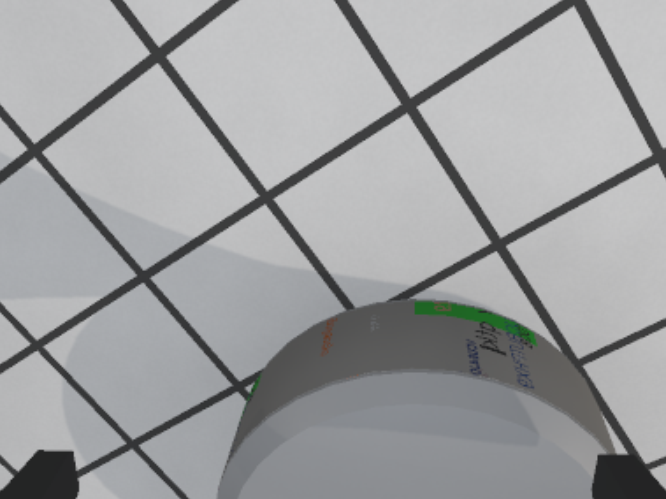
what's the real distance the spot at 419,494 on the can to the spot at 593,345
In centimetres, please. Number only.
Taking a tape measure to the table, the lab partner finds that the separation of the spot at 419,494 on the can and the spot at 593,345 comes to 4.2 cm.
4.2
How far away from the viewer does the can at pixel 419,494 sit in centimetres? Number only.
10.9
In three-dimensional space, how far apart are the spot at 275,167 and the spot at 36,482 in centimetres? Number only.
5.8
